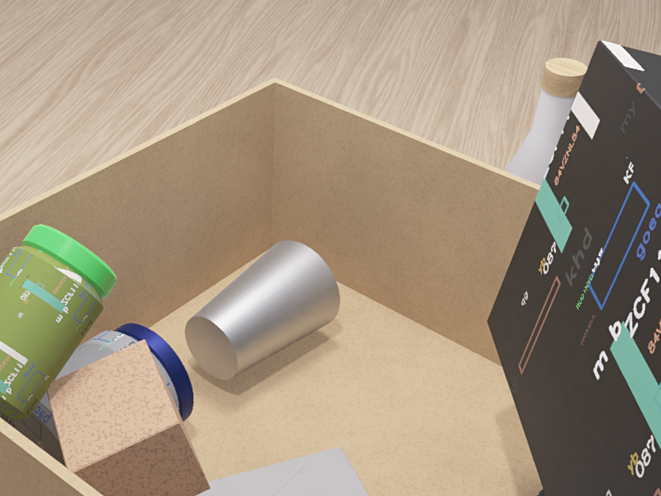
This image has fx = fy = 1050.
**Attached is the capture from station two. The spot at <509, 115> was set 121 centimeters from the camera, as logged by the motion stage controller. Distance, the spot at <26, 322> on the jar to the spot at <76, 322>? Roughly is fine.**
3 centimeters

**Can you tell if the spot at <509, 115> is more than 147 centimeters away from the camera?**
no

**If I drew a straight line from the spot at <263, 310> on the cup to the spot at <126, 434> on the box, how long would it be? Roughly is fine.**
23 centimeters

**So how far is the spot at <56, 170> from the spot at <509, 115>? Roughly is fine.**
51 centimeters

